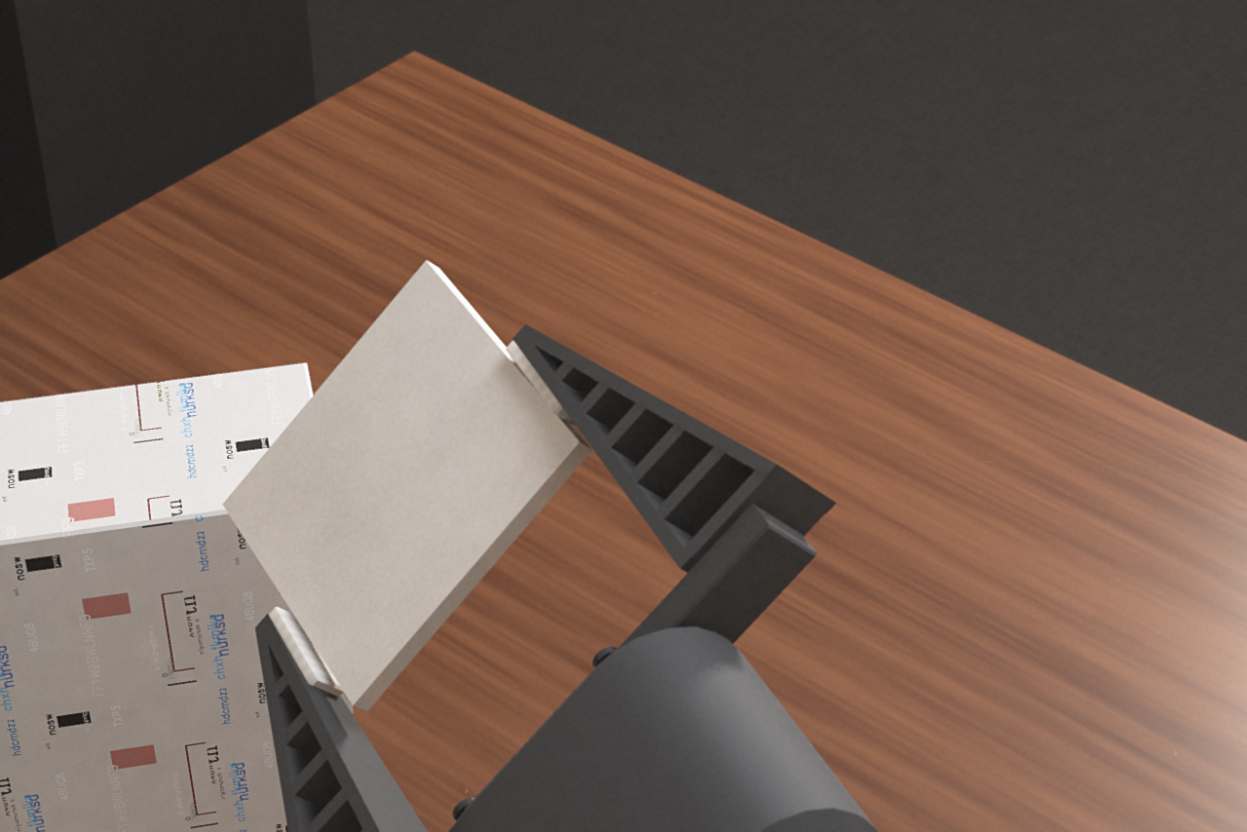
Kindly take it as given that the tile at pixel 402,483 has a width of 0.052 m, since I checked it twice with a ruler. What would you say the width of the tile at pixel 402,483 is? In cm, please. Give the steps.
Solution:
True size ≈ 5.2 cm (from the question)
No estimate is needed, so the answer is 5.2 cm.
